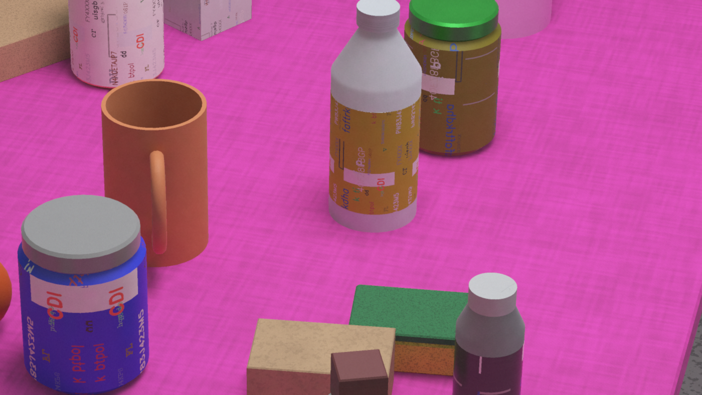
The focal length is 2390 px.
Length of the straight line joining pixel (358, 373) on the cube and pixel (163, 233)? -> ~0.34 m
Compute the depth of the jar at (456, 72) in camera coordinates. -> ~1.76 m
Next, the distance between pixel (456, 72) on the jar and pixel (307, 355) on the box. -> ~0.34 m
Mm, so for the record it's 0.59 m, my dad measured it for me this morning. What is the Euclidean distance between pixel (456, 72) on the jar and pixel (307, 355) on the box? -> 0.59 m
